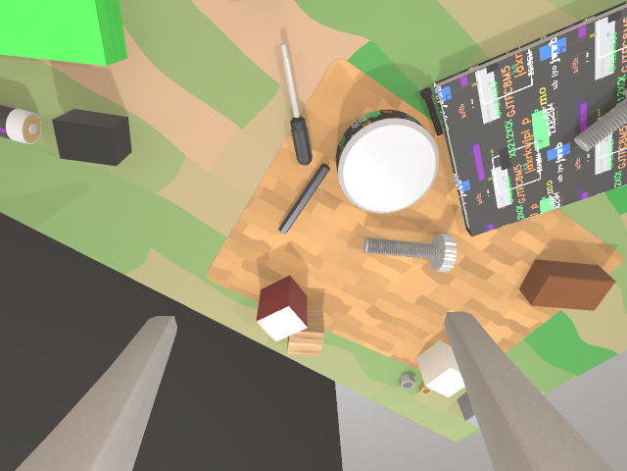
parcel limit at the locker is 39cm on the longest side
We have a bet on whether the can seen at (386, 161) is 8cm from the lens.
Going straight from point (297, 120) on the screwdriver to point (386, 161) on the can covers 8cm.
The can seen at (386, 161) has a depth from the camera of 30cm.
